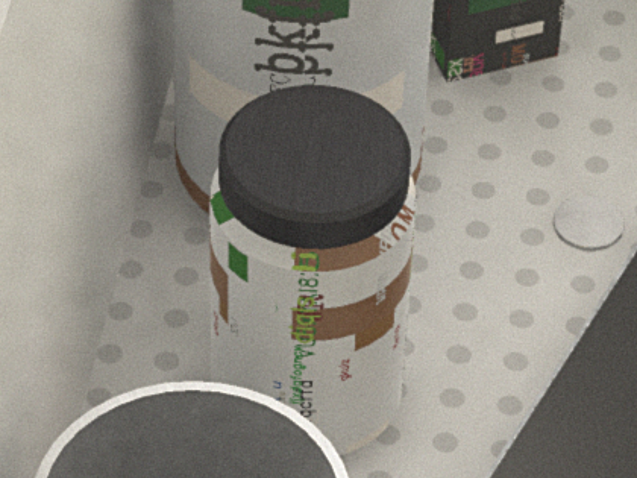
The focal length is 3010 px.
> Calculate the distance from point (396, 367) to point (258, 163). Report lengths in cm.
Close to 9.3 centimeters.
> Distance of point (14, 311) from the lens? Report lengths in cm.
Maybe 80.7 centimeters.
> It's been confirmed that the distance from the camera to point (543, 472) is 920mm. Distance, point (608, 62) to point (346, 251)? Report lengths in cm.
22.4 centimeters
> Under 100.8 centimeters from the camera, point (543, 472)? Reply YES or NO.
YES
